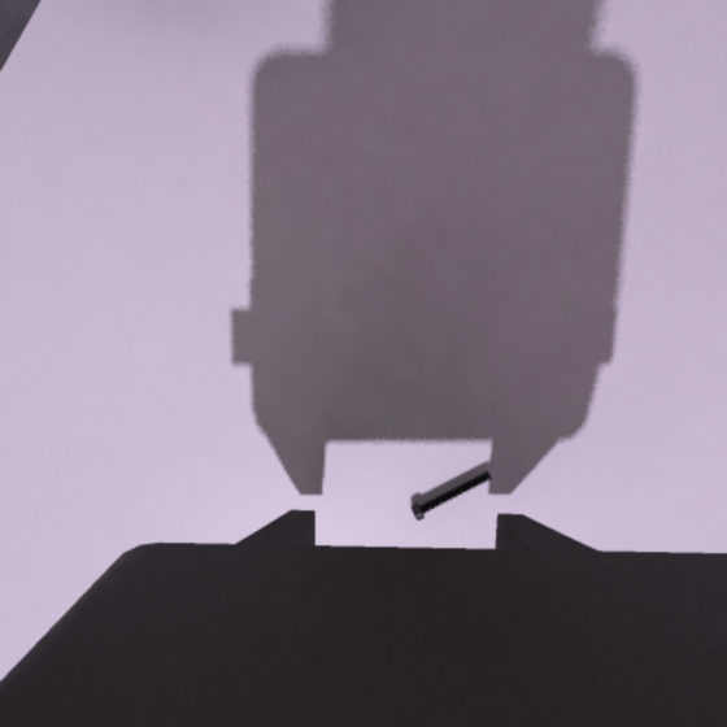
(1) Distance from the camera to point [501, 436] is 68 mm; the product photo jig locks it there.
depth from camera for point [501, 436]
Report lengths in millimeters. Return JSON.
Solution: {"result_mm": 68}
